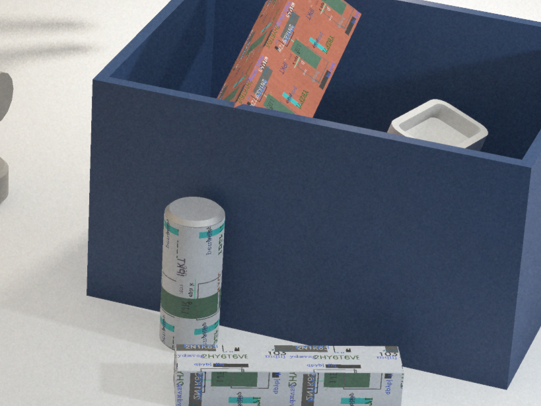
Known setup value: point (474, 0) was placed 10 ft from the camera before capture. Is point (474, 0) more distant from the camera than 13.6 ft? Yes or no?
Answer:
no
